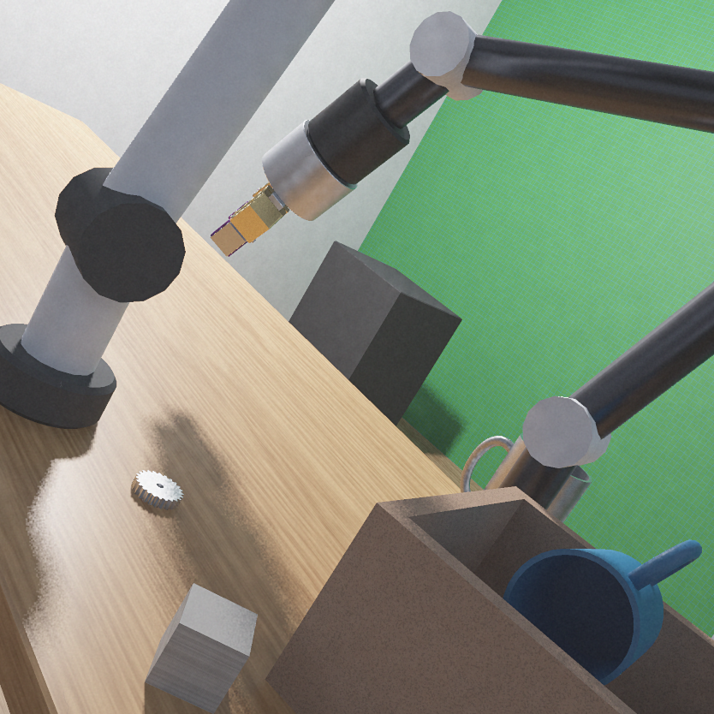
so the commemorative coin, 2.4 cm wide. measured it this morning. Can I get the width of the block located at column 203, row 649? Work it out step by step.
Distance from the camera ~ 40.9 cm
Opposite edges: (165, 631), (241, 668)
Size in the image = sqrt((241 - 165)**2 + (668 - 631)**2) = 85 px
Focal length ~ 850 px
True size = distance from the camera * size in the image / focal length = 40.9 * 85 / 850 = 4.1 cm
